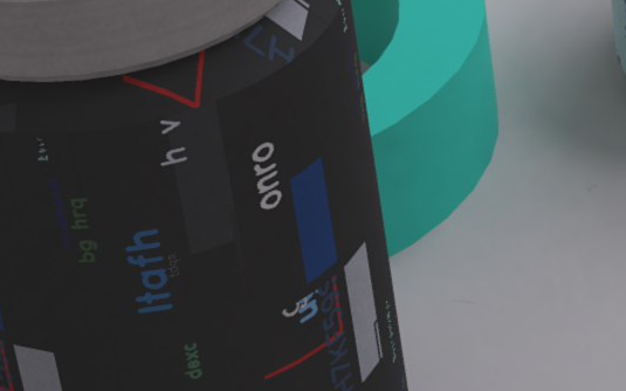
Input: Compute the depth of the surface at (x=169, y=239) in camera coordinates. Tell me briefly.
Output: About 14.8 inches.
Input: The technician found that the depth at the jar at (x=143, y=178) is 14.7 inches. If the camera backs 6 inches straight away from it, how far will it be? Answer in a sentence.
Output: That would be 20.7 inches.
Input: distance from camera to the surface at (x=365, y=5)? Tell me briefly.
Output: 20.8 inches from the camera.
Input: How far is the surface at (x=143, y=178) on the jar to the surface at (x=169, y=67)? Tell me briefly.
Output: 0.6 inches
